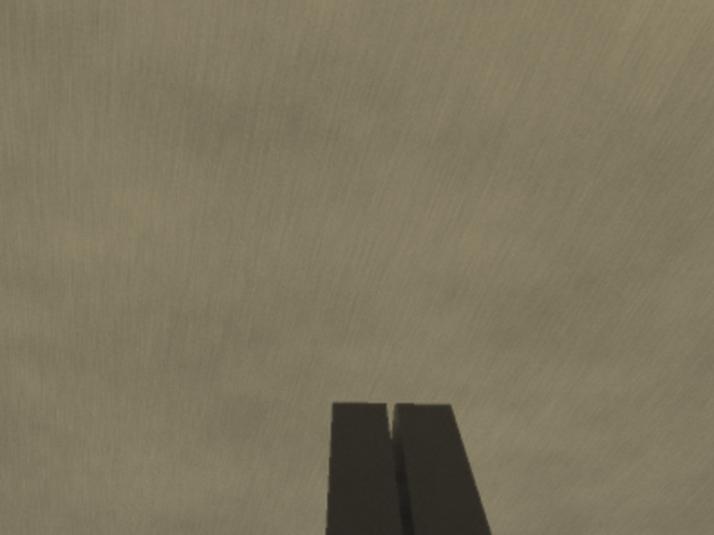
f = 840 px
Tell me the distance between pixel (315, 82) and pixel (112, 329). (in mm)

About 94 millimetres

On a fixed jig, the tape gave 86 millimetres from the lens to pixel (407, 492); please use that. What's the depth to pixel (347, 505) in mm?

About 83 millimetres

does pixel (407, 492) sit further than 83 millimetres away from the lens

Yep

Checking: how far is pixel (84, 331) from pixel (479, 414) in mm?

About 127 millimetres

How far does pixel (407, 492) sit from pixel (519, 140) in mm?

About 126 millimetres

